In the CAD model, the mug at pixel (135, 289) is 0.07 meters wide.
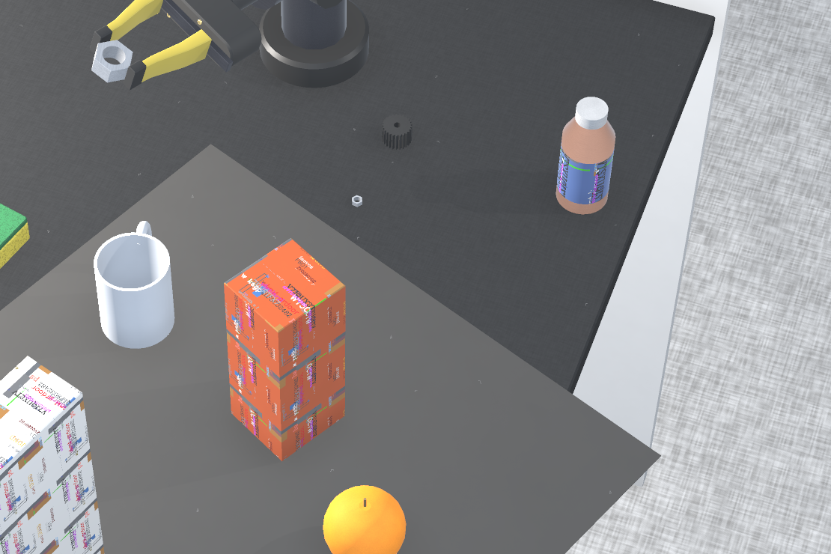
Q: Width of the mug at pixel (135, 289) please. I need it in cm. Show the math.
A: Actual size ≈ 7.0 cm (your figure)
So the width is 7.0 cm.
